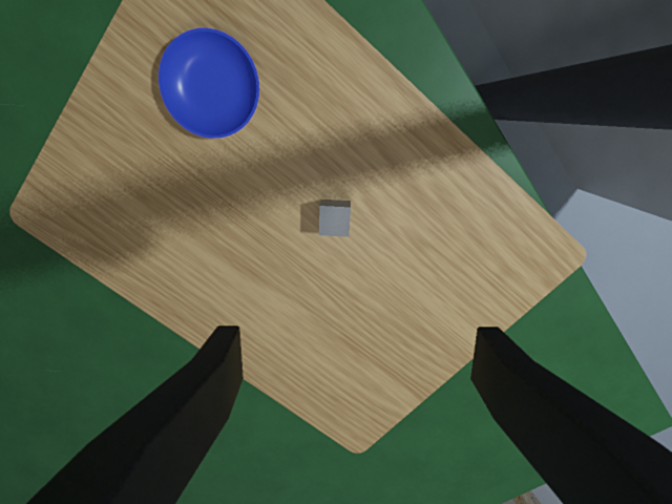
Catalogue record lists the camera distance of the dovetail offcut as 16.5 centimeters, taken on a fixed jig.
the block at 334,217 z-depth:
42.2 centimeters
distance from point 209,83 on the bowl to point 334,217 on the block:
19.2 centimeters
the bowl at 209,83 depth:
40.8 centimeters
